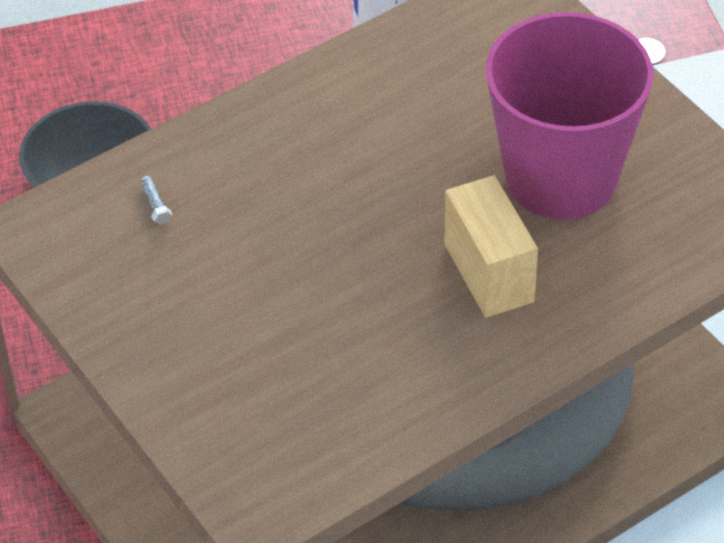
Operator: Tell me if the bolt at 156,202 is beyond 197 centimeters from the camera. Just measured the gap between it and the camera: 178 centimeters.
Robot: no
